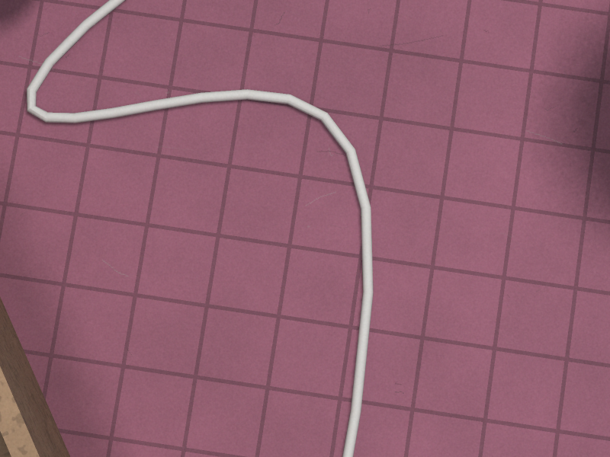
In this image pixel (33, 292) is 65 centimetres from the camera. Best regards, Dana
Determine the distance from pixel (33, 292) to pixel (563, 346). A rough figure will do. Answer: It comes to 16 centimetres.
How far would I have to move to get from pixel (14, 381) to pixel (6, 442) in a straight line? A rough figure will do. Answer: 3 centimetres
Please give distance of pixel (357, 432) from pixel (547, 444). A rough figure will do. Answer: Straight line: 6 centimetres.
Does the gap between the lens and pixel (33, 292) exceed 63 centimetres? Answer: Yes.
